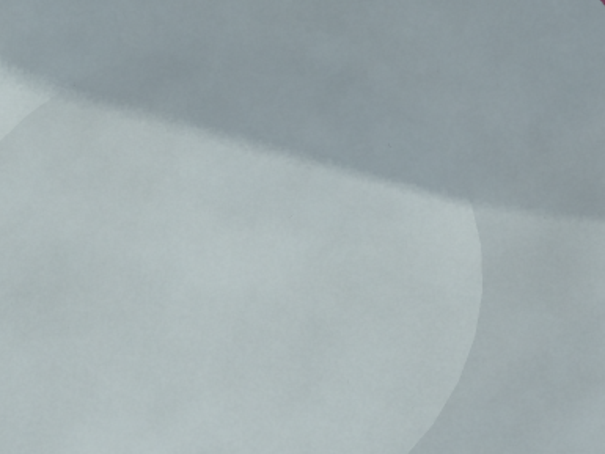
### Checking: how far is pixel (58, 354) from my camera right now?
around 44 cm

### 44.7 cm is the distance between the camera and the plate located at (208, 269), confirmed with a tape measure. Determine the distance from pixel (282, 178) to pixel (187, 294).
around 4.3 cm

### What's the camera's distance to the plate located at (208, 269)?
44.7 cm

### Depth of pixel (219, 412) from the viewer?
around 42.7 cm

